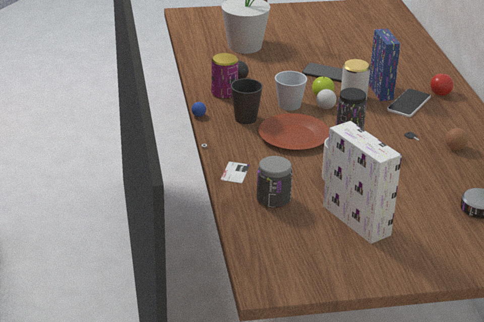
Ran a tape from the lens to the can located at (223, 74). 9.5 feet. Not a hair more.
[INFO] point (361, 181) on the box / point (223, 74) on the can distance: 2.5 feet
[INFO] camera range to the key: 9.1 feet
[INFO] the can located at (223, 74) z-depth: 9.5 feet
